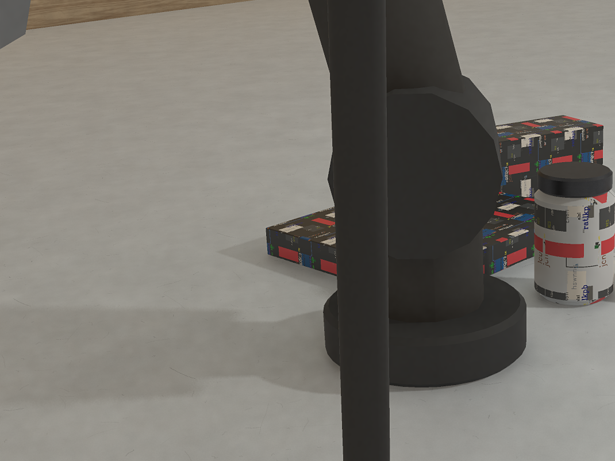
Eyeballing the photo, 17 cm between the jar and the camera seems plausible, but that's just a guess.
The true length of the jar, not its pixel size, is 11 cm.
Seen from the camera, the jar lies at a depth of 77 cm.
